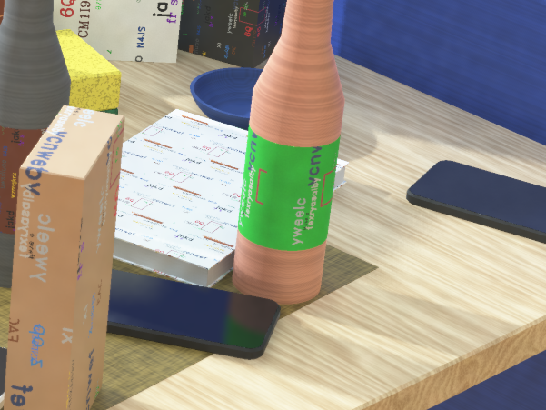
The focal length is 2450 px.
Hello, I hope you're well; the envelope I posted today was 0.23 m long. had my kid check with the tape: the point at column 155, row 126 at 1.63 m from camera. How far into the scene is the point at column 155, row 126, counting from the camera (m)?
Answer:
1.63
